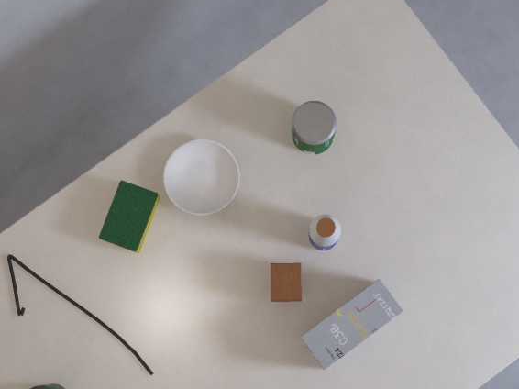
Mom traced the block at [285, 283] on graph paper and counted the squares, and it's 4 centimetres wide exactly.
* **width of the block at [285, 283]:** 4 centimetres
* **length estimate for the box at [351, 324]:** 13 centimetres
